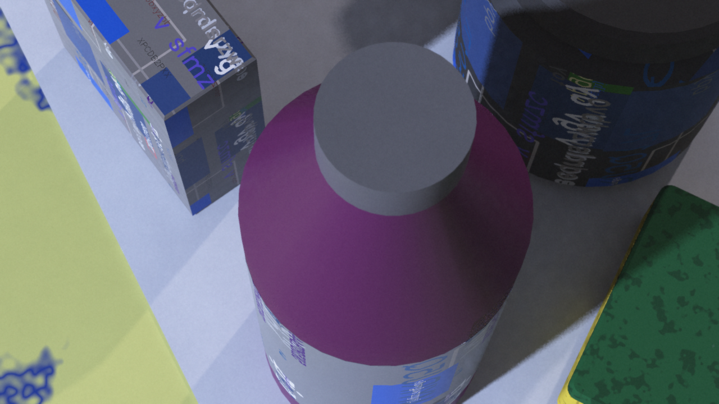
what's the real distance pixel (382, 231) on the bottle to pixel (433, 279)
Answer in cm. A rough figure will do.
2 centimetres
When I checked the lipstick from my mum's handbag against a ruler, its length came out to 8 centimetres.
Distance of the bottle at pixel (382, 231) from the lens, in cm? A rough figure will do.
27 centimetres
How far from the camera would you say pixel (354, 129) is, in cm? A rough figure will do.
26 centimetres
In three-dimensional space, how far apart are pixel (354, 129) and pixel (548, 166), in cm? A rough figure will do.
17 centimetres
